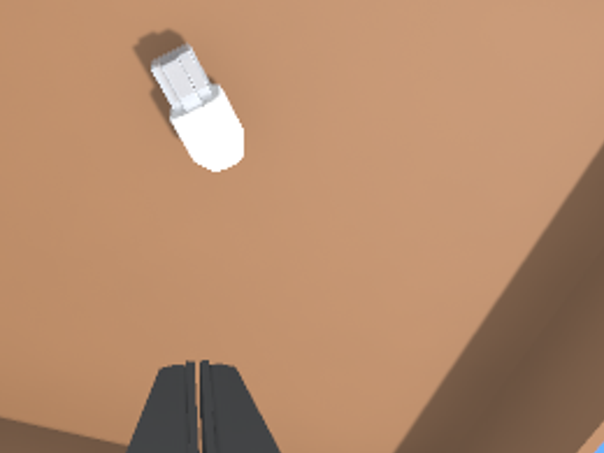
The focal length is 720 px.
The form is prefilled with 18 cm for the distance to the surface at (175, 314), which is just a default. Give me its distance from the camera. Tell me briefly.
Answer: 24.9 cm from the camera.
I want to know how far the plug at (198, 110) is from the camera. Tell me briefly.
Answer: About 19.4 cm.
